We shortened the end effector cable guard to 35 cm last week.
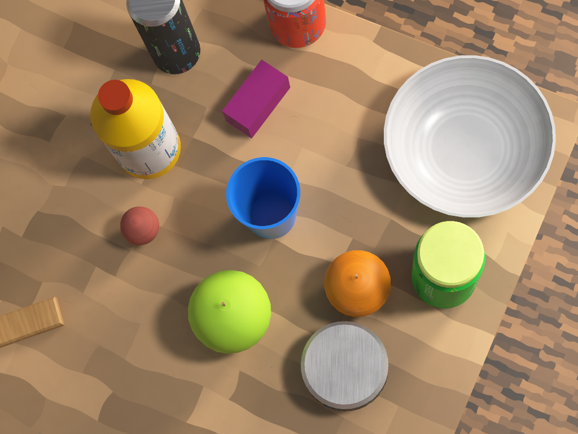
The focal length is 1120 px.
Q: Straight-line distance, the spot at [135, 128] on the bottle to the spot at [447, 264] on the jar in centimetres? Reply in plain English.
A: The distance from the spot at [135, 128] on the bottle to the spot at [447, 264] on the jar is 31.9 cm.
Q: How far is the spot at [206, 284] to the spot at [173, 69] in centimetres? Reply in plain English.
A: In the real scene, the spot at [206, 284] and the spot at [173, 69] are separated by 25 cm, point to point.
